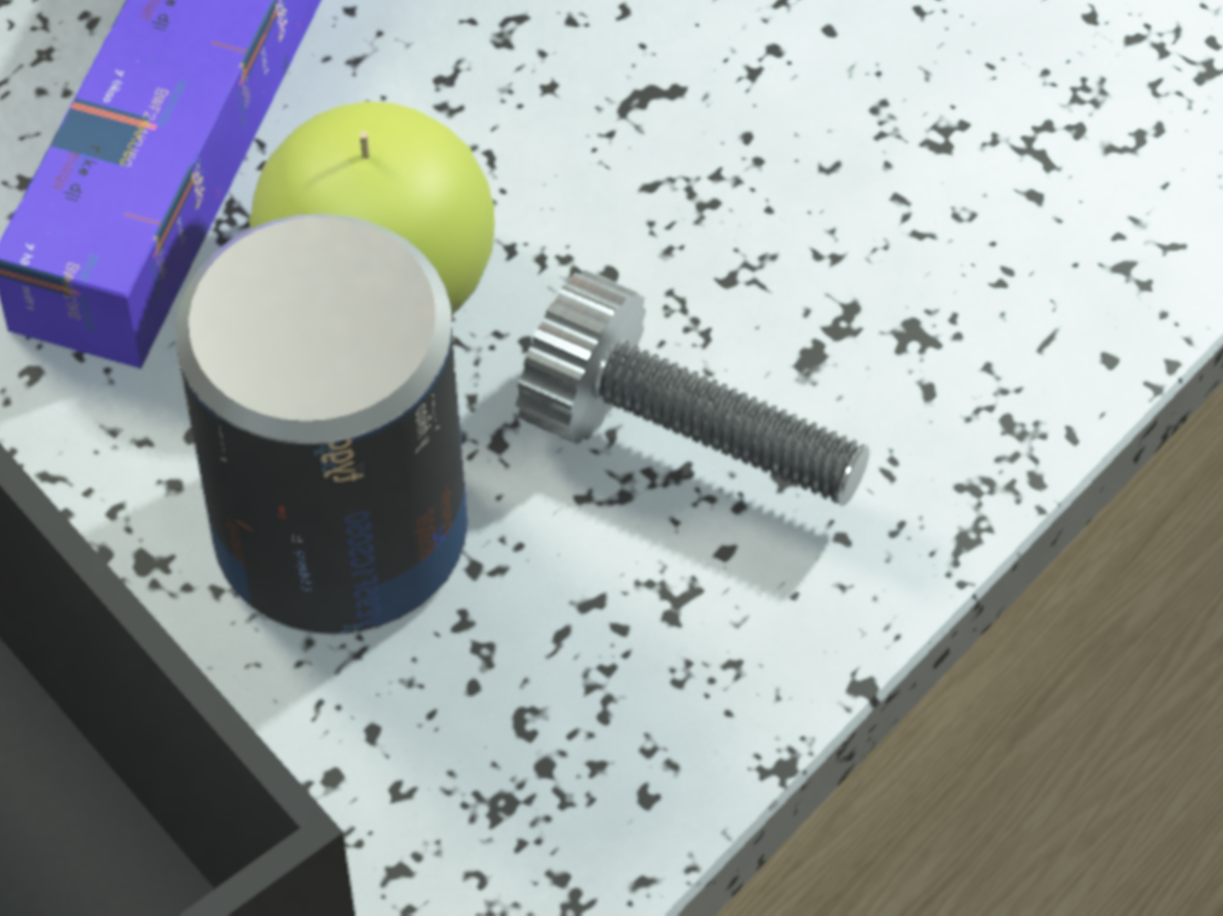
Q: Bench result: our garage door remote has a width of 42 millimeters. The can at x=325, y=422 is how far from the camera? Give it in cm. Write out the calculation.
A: True size ≈ 7.2 cm
Endpoints: (192, 436), (458, 413)
Apparent size = √((458 - 192)² + (436 - 413)²) = 267 px
Focal length ≈ 4060 px
Depth = focal length × true size / apparent size = 4060 × 7.2 / 267 = 109.5 cm
